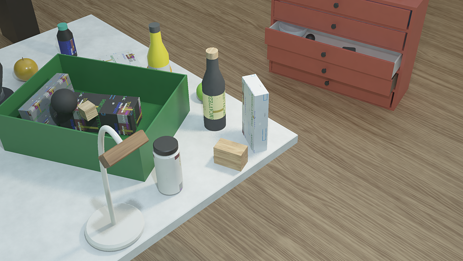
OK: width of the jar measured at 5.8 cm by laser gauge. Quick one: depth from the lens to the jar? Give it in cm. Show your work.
Actual span = 5.8 cm, as given
Edges: (155, 166), (181, 163)
Span in the image = √((181 − 155)² + (166 − 163)²) = 26 px
Focal length ≈ 520 px
Distance from the camera = focal length × actual span / span in the image = 520 × 5.8 / 26 = 116.0 cm
